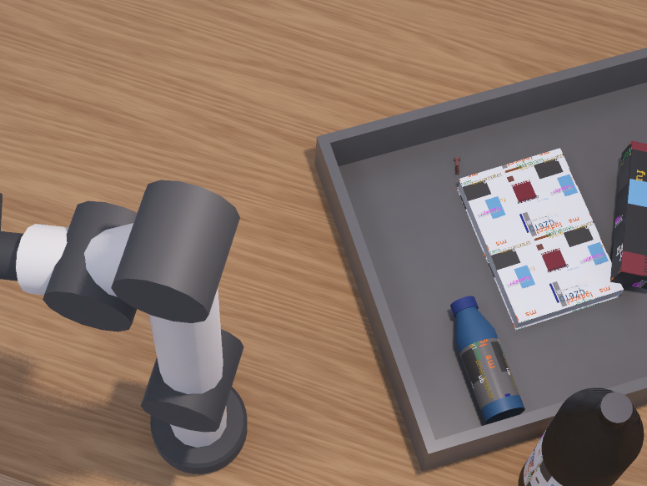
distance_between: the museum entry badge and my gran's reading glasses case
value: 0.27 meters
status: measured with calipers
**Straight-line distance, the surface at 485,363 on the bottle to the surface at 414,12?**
0.49 meters

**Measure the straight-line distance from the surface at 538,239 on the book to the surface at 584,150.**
0.15 meters

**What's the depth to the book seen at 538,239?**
1.8 meters

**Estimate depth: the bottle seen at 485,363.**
1.71 meters

